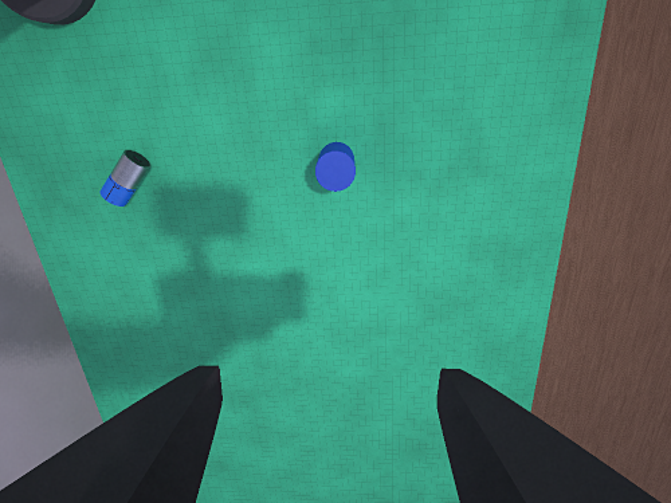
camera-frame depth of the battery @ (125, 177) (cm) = 38.4
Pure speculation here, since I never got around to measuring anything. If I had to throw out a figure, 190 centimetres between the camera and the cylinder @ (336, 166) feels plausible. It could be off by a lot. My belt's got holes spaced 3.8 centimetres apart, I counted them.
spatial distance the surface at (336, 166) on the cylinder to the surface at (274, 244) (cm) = 12.6
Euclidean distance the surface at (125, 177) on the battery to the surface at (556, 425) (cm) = 196.5
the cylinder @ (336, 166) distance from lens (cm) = 34.8
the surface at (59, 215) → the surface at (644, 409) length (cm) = 215.1
